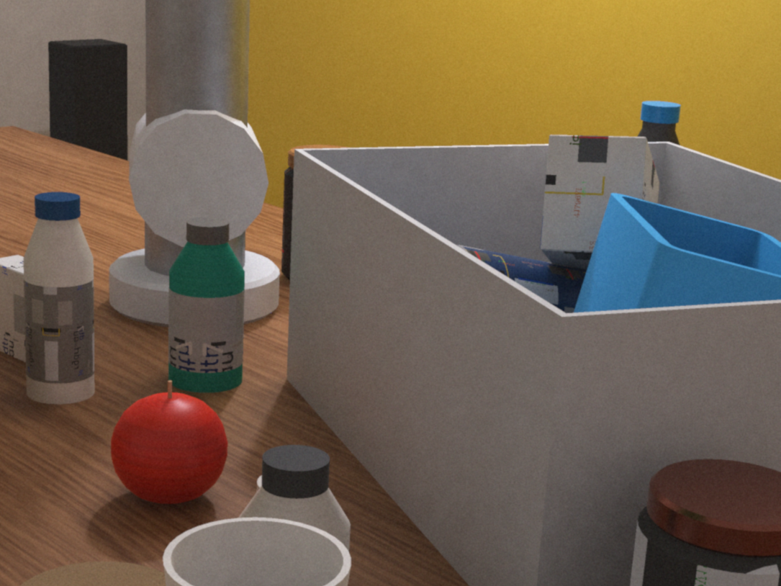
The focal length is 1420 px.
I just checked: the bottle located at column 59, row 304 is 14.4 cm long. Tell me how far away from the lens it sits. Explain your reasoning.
Real size = 14.4 cm (as stated)
Opposite edges: (57, 192), (60, 403)
Apparent size = √((60 - 57)² + (403 - 192)²) = 211 px
Depth = focal length × real size / apparent size = 1420 × 14.4 / 211 = 96.9 cm
